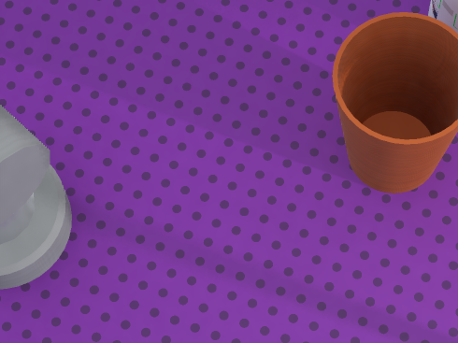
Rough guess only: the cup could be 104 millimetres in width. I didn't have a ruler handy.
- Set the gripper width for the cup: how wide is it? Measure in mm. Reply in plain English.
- The width across the cup works out to 84 millimetres.
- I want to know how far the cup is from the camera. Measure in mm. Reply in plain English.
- The distance between the lens and the cup is 932 millimetres.
